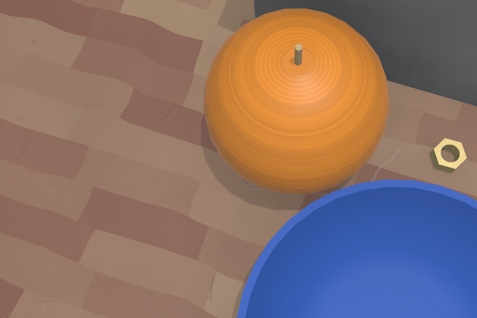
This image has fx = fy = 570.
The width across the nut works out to 0.016 m.
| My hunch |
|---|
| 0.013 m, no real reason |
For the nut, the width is 0.016 m.
